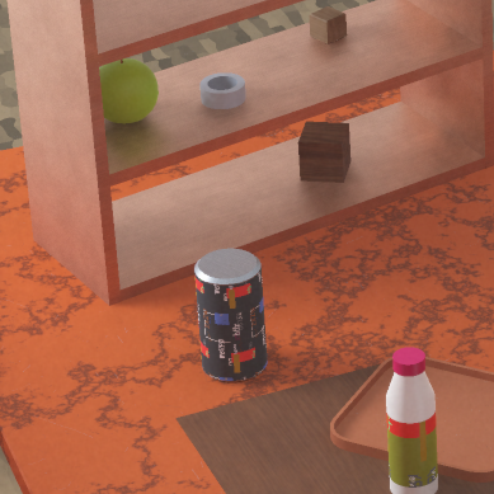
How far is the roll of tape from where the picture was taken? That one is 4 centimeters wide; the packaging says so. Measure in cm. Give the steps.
Physical size ≈ 4.0 cm, as given
Endpoints: (201, 92), (244, 89)
Size in pixels = √((244 − 201)² + (92 − 89)²) = 43 px
Focal length ≈ 3030 px
Distance = focal length × physical size / size in pixels = 3030 × 4.0 / 43 = 281.9 cm
